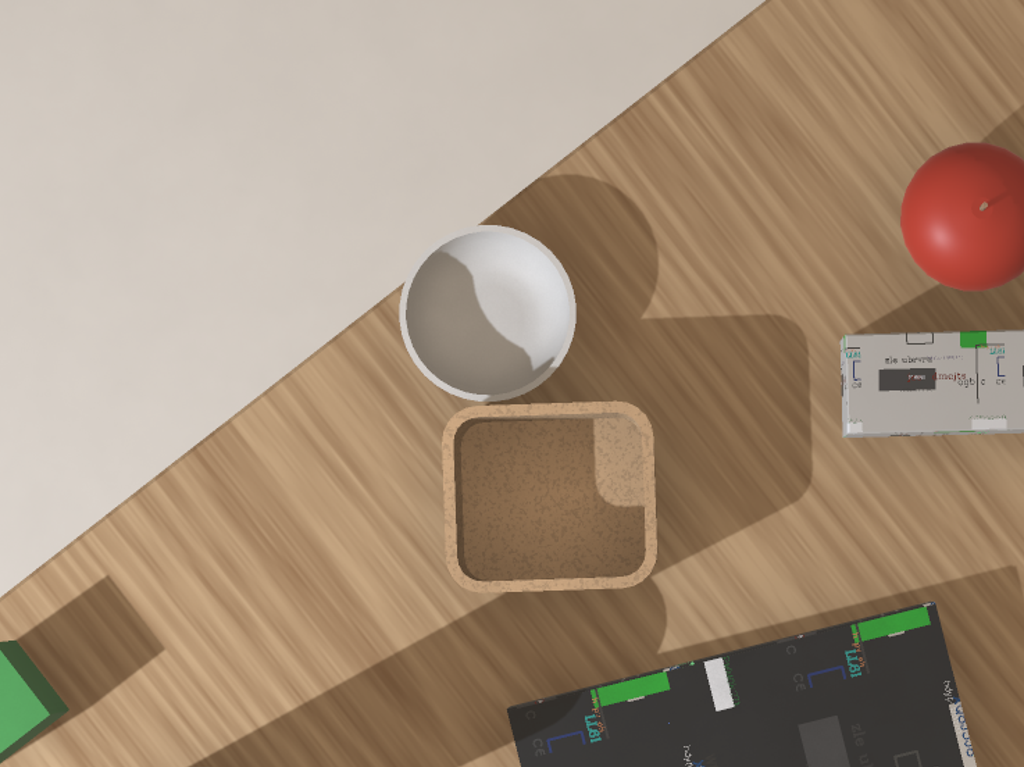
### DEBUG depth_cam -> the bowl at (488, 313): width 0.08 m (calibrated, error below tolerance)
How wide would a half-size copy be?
0.04 m.

